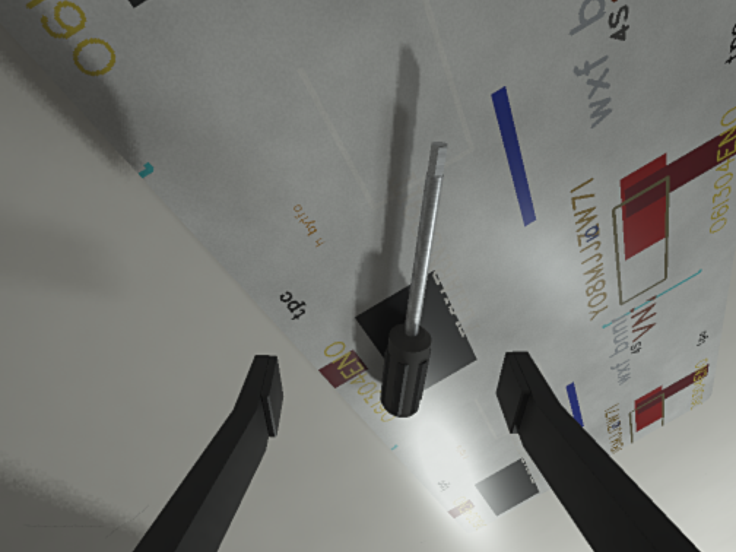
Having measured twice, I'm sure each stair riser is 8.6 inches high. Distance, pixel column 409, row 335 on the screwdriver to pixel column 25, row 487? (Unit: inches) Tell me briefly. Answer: 6.7 inches or so.
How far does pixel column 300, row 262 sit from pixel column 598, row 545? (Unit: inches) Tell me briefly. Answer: Close to 4.5 inches.
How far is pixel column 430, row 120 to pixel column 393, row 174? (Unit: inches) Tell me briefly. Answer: 0.8 inches
